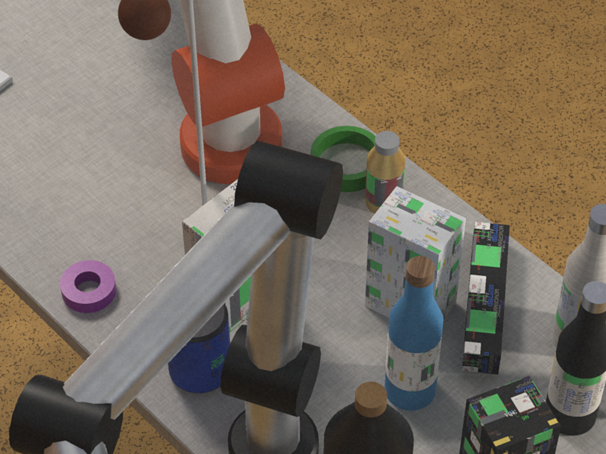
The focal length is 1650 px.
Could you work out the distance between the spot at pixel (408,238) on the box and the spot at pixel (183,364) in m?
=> 0.29 meters.
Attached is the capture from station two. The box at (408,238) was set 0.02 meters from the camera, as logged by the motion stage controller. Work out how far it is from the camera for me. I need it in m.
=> I think there's been a mix-up: it looks like 1.86 meters, not 0.02 meters.
